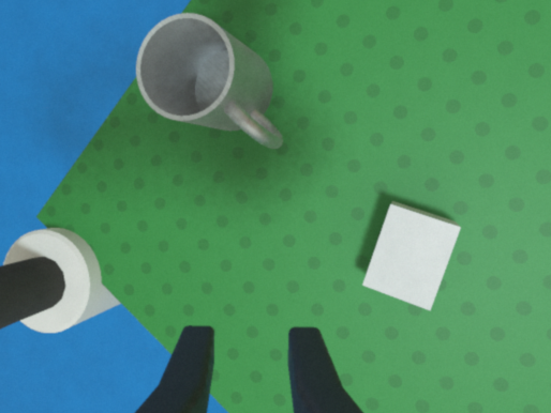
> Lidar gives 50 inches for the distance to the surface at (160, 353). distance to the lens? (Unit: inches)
50 inches.
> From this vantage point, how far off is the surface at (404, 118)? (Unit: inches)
15 inches.
